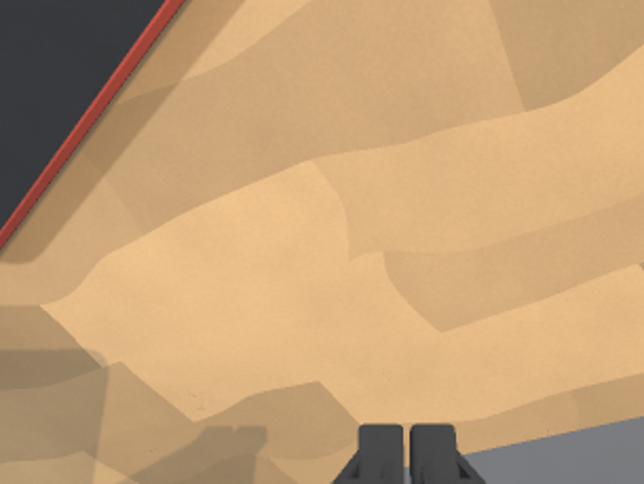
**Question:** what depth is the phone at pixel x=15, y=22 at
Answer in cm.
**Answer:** 12.7 cm

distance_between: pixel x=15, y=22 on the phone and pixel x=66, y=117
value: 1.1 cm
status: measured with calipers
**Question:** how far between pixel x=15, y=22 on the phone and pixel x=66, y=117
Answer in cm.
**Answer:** 1.1 cm

